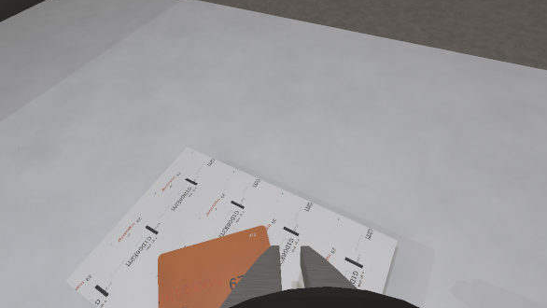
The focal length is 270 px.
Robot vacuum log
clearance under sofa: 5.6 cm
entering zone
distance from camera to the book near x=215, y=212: 23.6 cm
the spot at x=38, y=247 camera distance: 26.4 cm
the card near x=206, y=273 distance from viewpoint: 20.6 cm
